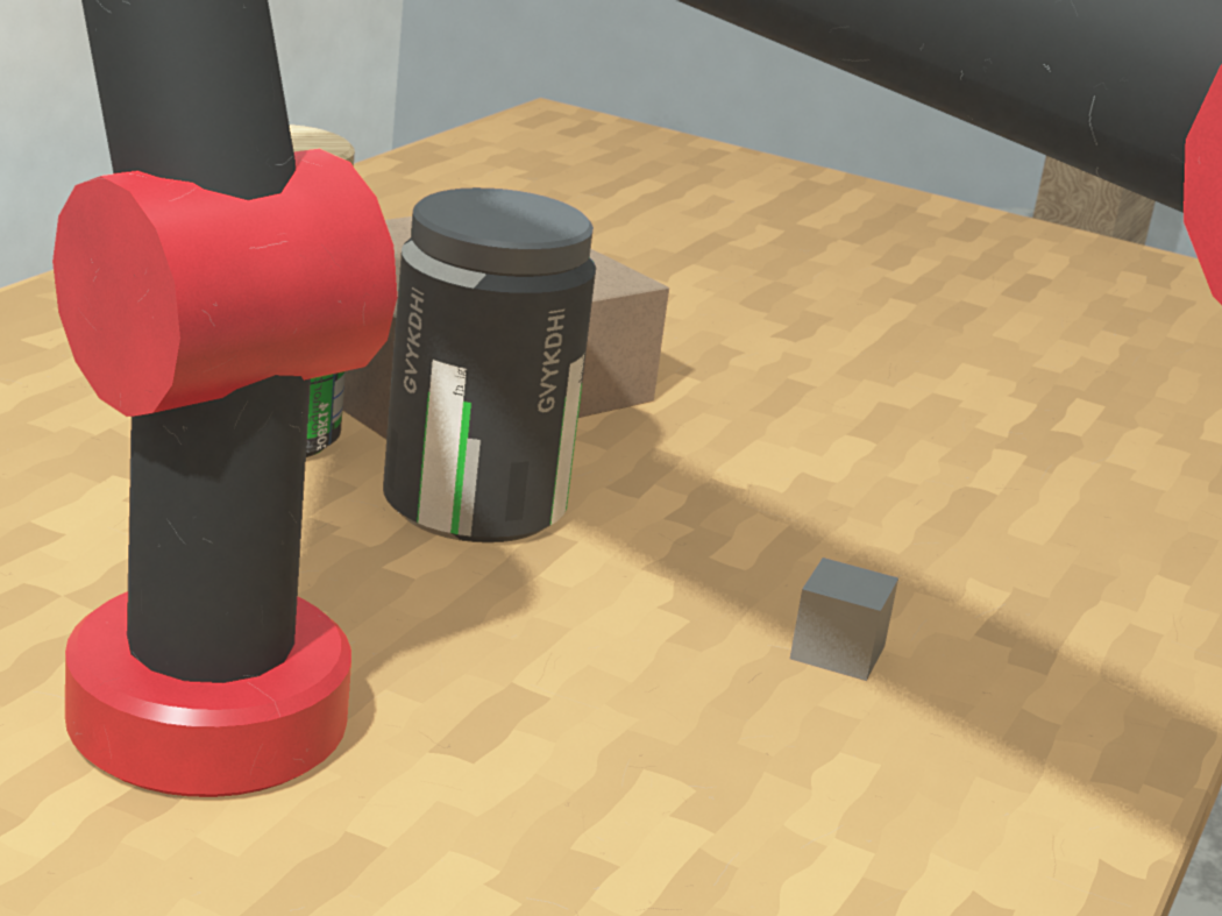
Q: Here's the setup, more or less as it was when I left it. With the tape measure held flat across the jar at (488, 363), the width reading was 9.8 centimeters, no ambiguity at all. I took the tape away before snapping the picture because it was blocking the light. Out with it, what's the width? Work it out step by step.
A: Physical size ~ 9.8 cm (your figure)
No estimate is needed, so the answer is 9.8 cm.
